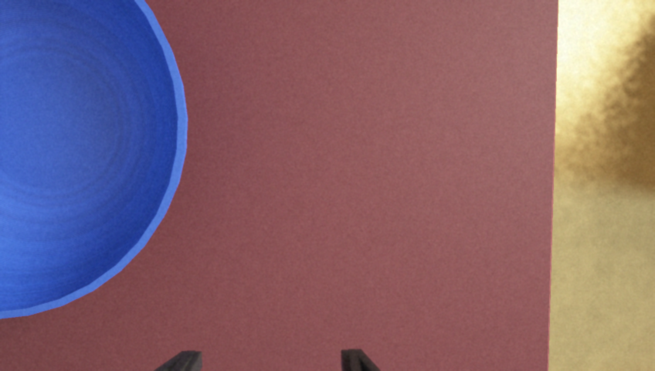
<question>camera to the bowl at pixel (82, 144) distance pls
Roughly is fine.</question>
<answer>approximately 0.21 m</answer>
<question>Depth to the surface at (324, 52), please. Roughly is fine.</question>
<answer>approximately 0.21 m</answer>
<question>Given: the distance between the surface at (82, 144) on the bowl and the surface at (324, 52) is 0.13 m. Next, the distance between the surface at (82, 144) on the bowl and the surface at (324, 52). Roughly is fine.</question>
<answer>0.13 m</answer>
